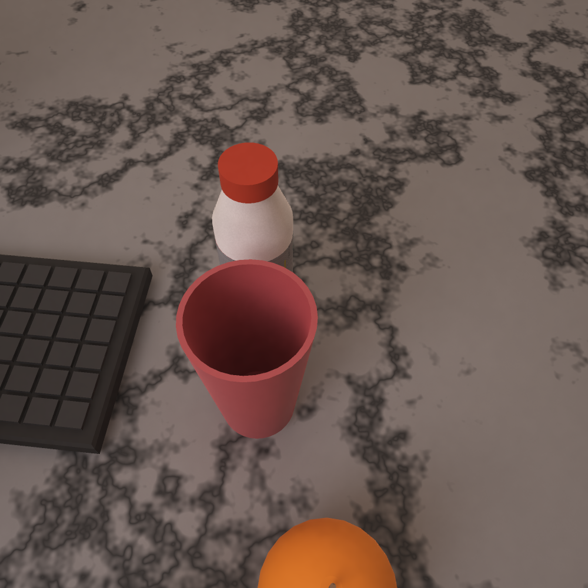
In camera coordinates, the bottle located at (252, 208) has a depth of 0.277 m.
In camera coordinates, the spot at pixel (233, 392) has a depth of 0.248 m.
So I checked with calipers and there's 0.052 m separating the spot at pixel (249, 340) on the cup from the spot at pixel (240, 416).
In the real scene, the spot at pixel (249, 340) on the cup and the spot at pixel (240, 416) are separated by 0.052 m, point to point.
